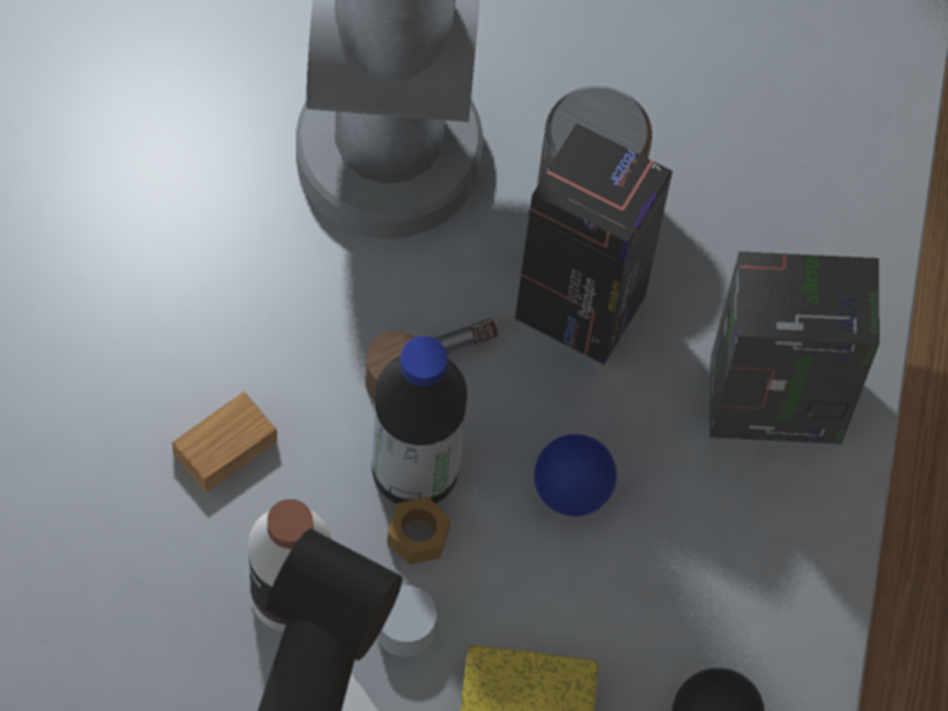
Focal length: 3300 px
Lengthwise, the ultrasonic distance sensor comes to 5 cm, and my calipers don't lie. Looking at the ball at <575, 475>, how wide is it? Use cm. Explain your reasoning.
Distance ≈ 224.9 cm
Edges: (534, 474), (616, 474)
Apparent size = 616 - 534 = 82 px
True size = distance · apparent size / focal length = 224.9 · 82 / 3300 = 5.6 cm
